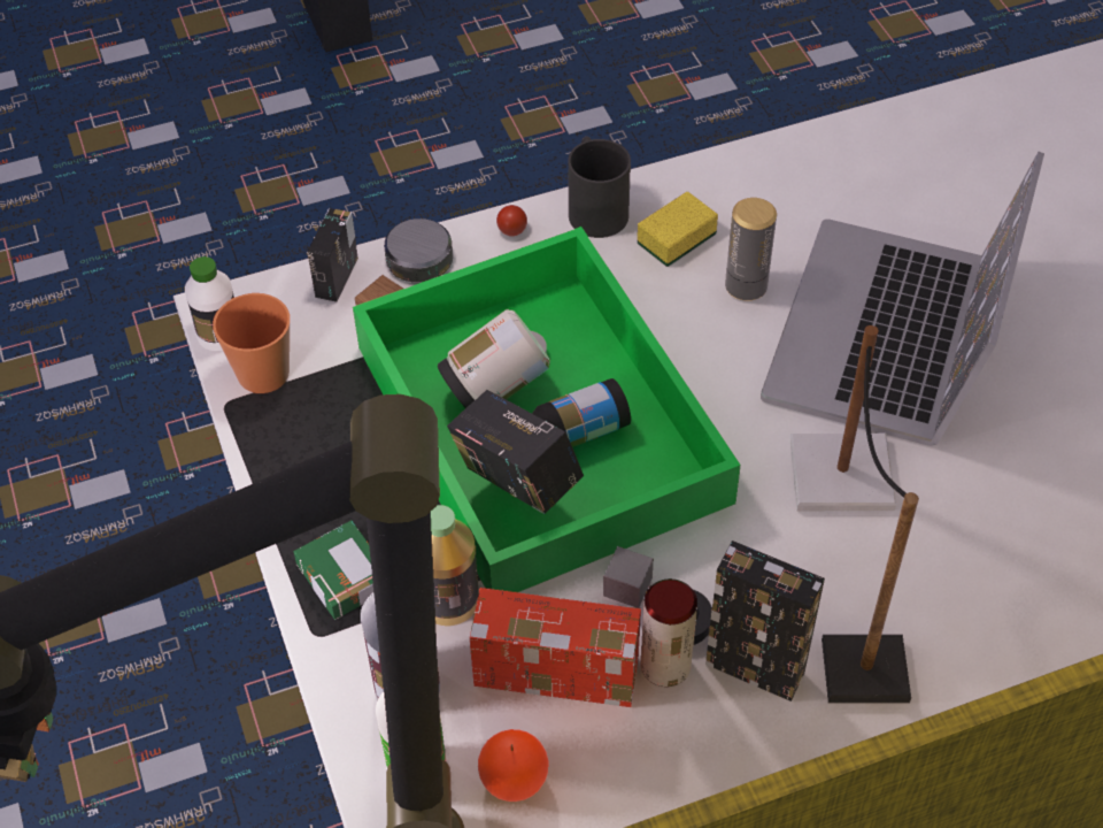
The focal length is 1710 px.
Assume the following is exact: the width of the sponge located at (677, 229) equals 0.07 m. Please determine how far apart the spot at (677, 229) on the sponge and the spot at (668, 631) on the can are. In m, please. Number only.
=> 0.67
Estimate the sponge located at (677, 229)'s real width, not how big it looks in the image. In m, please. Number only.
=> 0.07
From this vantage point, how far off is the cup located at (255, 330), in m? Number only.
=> 2.15
